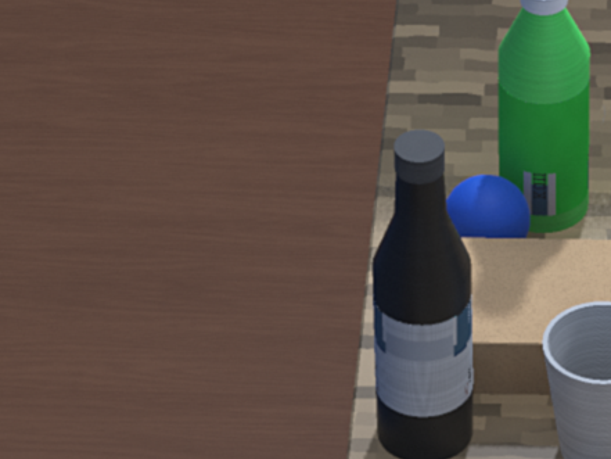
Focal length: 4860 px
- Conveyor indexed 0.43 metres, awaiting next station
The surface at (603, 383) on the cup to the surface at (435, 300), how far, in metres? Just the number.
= 0.11
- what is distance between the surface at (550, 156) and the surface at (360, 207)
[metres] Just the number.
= 1.1
